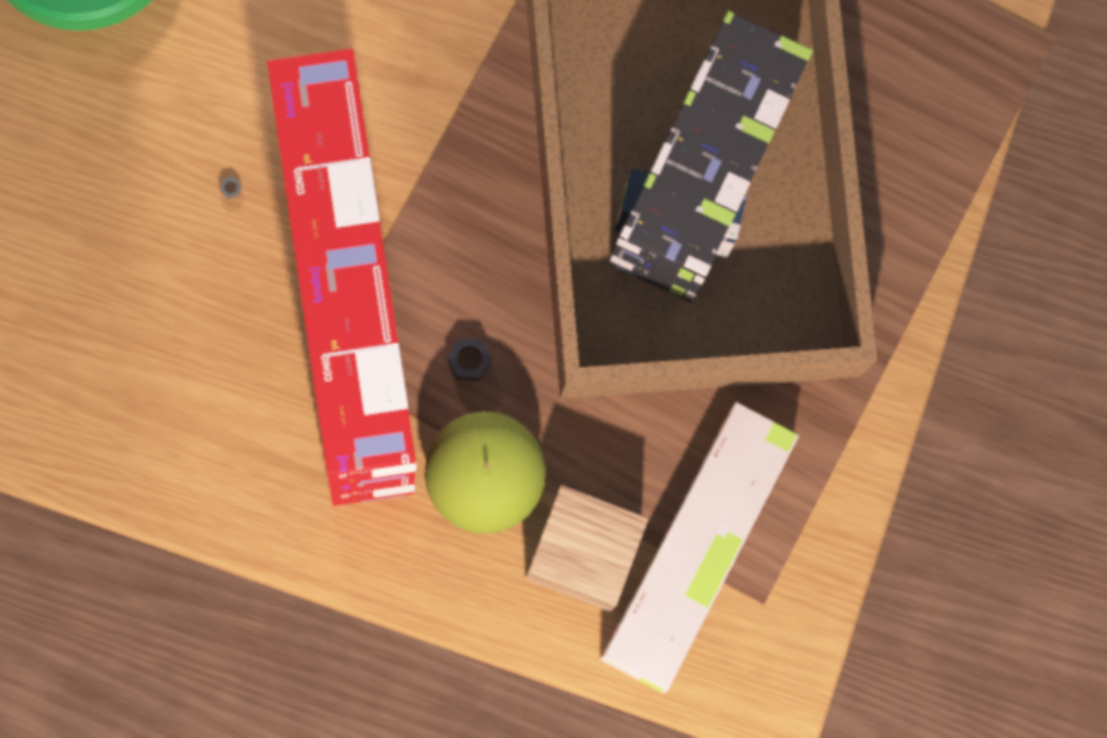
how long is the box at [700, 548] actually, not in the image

0.6 feet

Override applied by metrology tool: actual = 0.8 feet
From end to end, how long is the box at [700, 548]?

0.8 feet

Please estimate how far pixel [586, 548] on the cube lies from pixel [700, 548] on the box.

0.3 feet

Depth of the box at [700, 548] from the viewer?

8.8 feet

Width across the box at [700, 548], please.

0.2 feet

